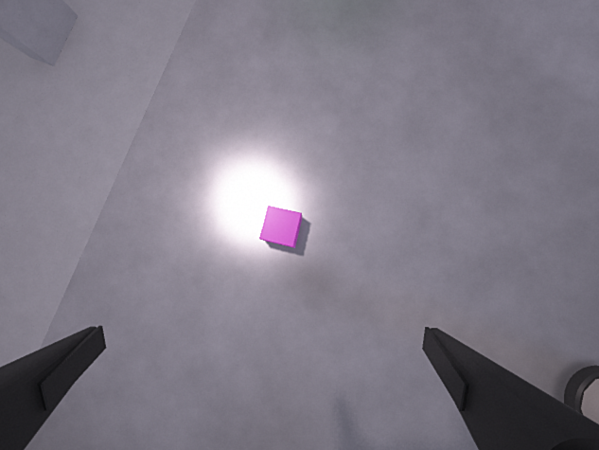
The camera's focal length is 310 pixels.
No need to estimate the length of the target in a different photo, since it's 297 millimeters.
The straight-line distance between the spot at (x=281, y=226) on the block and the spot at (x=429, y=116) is 266 millimeters.
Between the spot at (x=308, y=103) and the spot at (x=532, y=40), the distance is 335 millimeters.
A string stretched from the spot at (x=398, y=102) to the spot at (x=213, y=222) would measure 316 millimeters.
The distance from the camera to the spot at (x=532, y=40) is 452 millimeters.
